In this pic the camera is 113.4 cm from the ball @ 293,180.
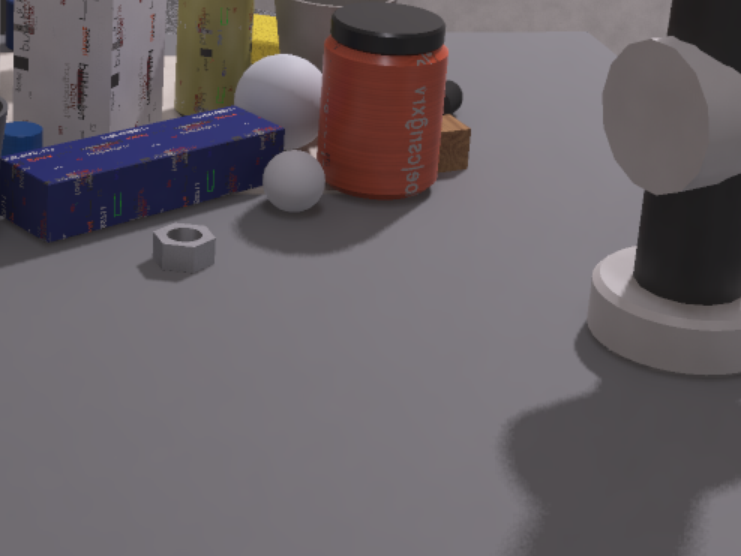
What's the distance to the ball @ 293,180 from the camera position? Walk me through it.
Depth ≈ 113.4 cm (as stated)
Answer: 113.4 cm
